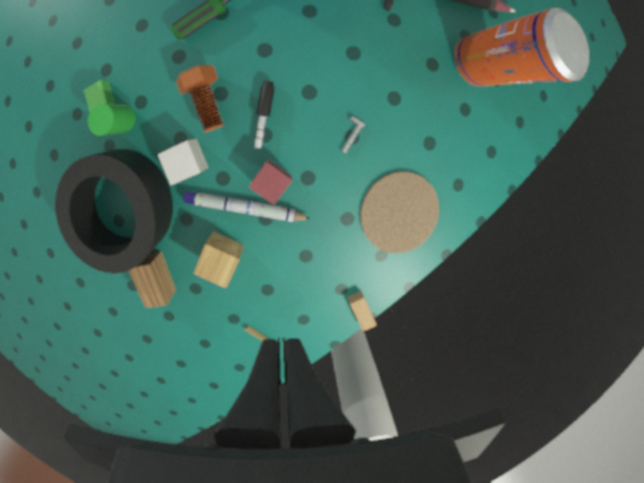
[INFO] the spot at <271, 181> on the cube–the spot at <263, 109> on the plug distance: 6.4 centimetres.
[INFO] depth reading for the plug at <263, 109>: 24 centimetres.
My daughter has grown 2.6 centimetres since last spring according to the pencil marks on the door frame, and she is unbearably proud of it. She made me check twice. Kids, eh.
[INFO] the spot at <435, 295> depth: 128.7 centimetres.
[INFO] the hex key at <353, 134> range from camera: 26.5 centimetres.
